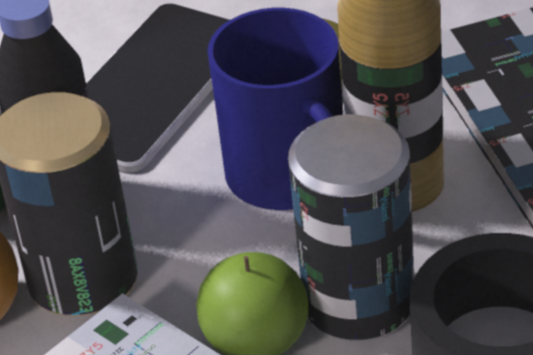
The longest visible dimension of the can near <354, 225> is 5 inches.
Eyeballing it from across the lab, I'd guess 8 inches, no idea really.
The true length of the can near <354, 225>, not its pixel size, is 5 inches.
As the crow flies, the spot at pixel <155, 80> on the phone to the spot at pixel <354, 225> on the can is 11 inches.
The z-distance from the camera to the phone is 47 inches.
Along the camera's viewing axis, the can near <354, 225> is 38 inches out.
